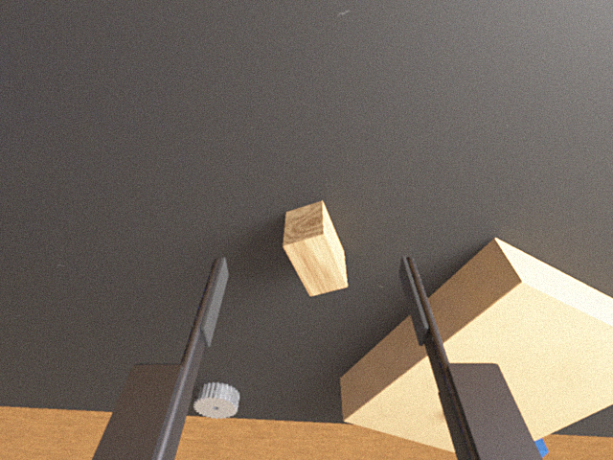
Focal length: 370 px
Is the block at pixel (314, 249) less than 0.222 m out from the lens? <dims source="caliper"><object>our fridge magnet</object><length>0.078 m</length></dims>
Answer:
no
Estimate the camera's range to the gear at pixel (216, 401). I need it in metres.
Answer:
0.445 m
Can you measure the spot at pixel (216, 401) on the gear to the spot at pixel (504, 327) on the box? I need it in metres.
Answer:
0.334 m
